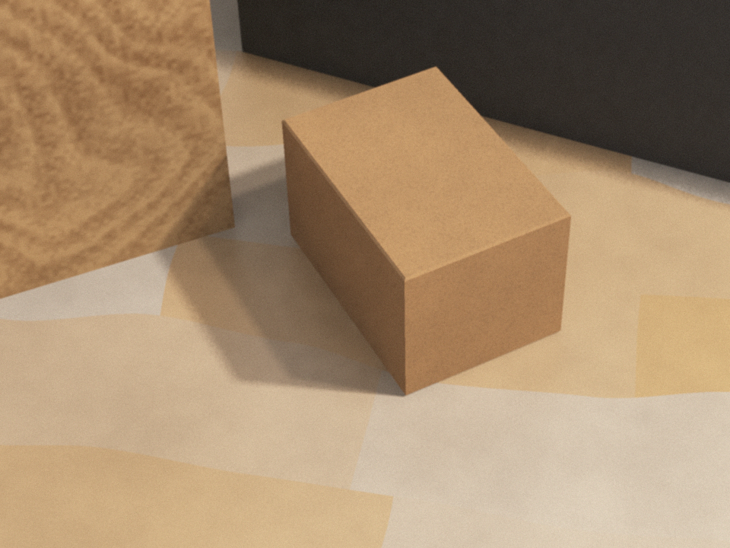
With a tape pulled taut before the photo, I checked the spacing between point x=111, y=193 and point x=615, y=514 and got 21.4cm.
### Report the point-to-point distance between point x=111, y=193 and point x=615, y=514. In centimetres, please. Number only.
21.4

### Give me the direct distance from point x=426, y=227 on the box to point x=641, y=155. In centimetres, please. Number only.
14.4

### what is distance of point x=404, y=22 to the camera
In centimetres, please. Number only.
65.1

